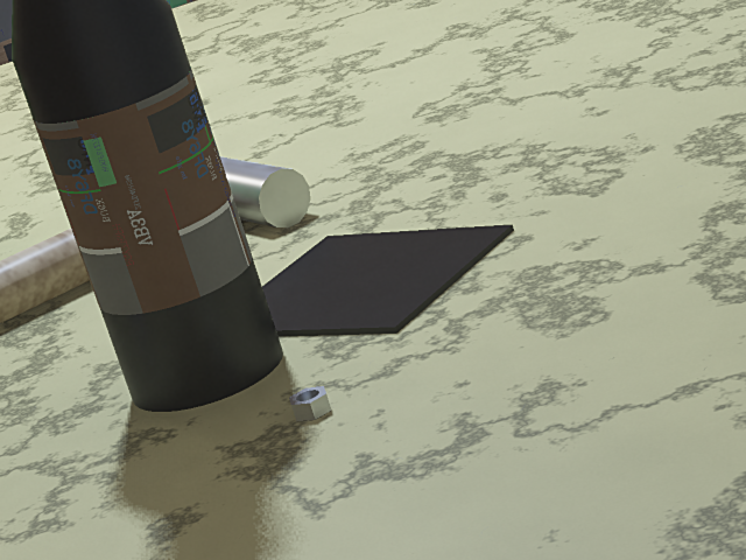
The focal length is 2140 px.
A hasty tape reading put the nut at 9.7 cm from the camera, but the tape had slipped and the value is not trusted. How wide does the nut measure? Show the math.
Depth ≈ 74.1 cm
Opposite edges: (293, 409), (327, 398)
Size in the image = √((327 − 293)² + (409 − 398)²) = 36 px
True size = depth × size in the image / focal length = 74.1 × 36 / 2140 = 1.2 cm
